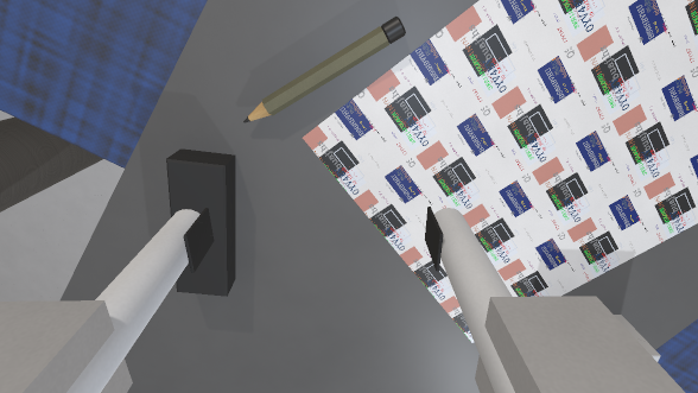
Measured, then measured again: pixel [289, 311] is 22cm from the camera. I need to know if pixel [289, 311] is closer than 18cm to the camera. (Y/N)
N
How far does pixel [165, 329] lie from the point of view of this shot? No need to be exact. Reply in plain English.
The depth of pixel [165, 329] is 23cm.
